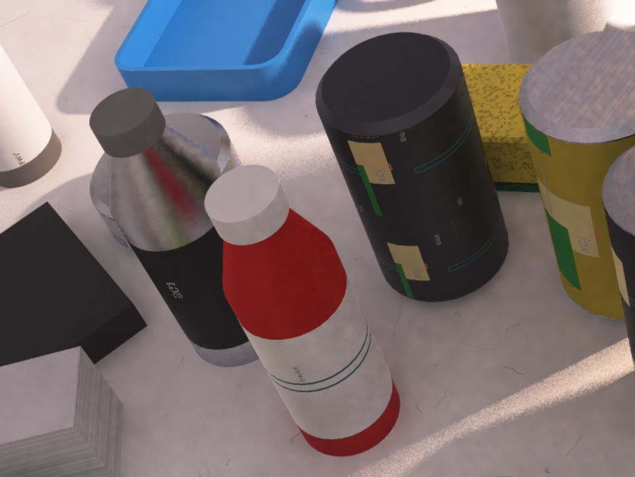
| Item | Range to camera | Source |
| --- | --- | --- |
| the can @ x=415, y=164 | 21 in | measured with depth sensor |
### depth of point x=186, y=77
roughly 30.1 in

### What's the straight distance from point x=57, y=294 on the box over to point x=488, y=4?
roughly 12.7 in

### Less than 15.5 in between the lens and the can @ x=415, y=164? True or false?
false

